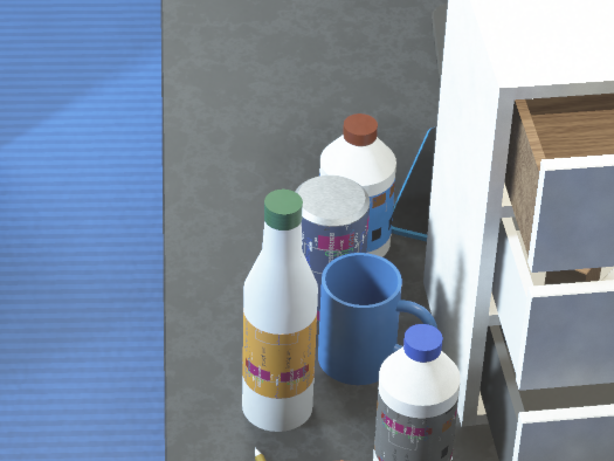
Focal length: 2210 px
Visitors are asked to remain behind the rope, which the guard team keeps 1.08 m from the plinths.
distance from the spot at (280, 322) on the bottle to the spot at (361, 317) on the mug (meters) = 0.1
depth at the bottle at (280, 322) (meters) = 1.77
